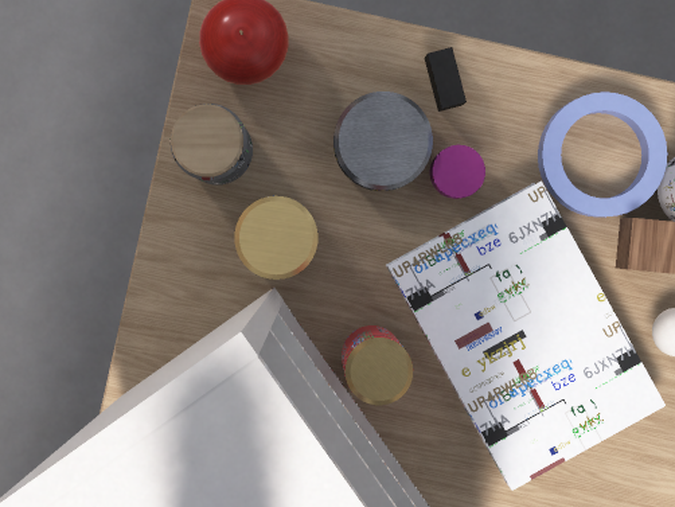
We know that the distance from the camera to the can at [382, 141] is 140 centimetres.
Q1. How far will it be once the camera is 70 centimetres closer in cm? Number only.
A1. 70

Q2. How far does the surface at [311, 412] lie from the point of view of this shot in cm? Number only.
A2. 100.4

